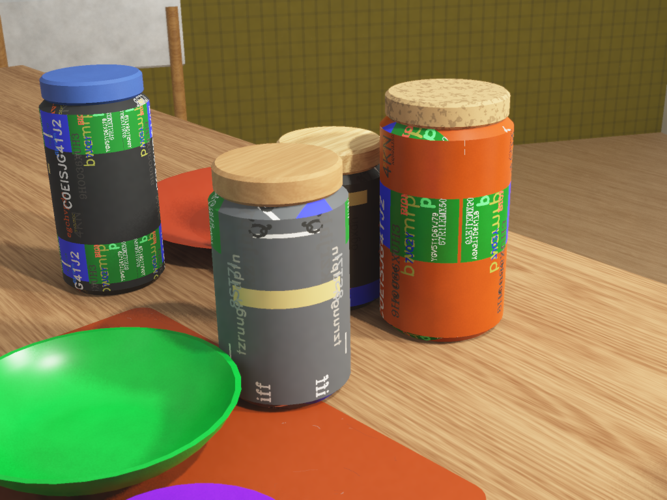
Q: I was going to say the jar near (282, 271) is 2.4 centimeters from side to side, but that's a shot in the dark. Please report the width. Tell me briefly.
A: Close to 7.1 centimeters.
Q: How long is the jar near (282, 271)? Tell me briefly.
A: Looks like 14.3 centimeters.
